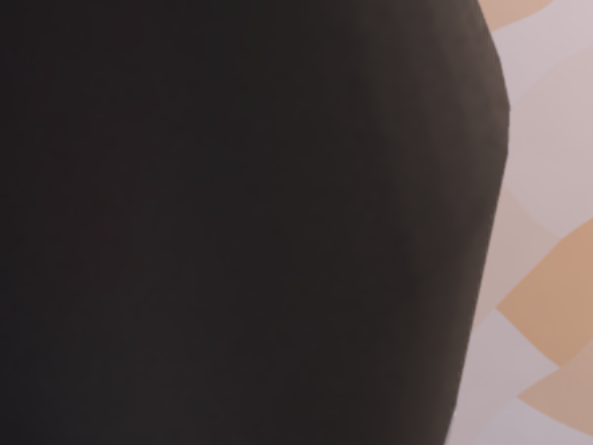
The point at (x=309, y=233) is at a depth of 15.5 cm.
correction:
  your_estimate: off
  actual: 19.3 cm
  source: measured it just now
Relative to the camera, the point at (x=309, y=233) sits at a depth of 19.3 cm.
